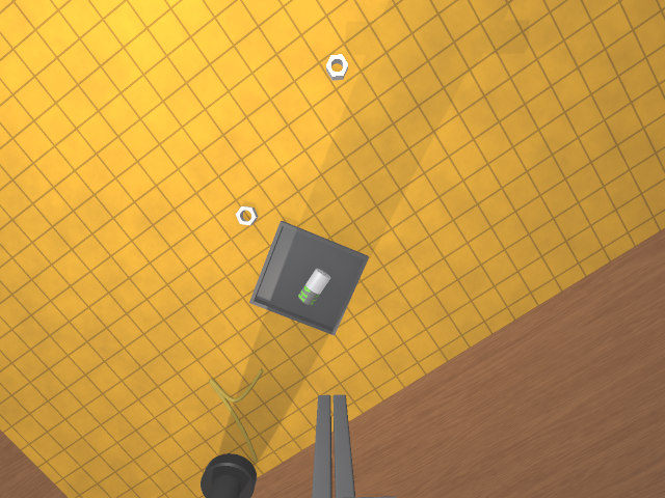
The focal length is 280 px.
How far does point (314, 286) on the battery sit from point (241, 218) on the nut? 0.145 metres
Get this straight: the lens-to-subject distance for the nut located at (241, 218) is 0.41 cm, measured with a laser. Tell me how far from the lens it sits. Roughly 0.41 metres. The 0.41 cm figure must have the wrong number or unit.
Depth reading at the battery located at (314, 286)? 0.407 metres
